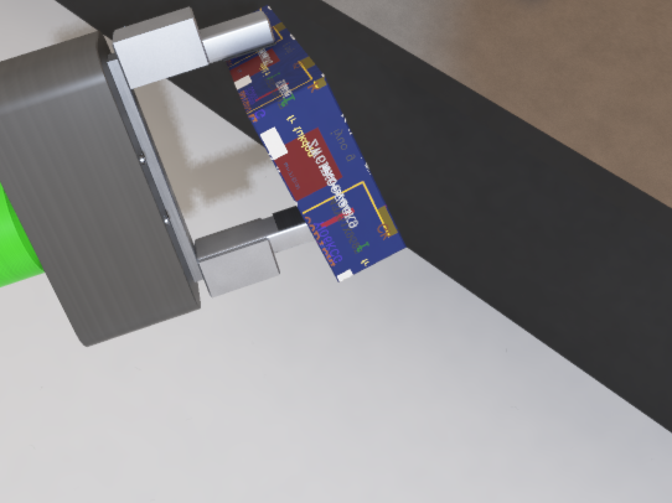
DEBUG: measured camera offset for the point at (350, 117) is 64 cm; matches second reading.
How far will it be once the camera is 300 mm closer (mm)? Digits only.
340

